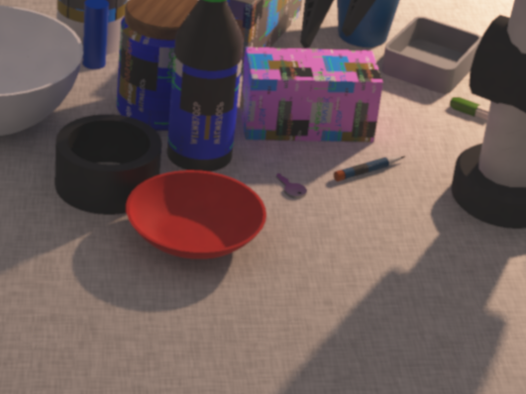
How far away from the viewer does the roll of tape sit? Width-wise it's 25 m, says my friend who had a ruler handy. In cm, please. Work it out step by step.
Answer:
25 m can't be right, so I'll go by the picture.
Real span ≈ 9.4 cm
Endpoints: (56, 162), (160, 166)
Span in pixels = √((160 − 56)² + (166 − 162)²) = 104 px
Focal length ≈ 1500 px
Depth = focal length × real span / span in pixels = 1500 × 9.4 / 104 = 135.6 cm
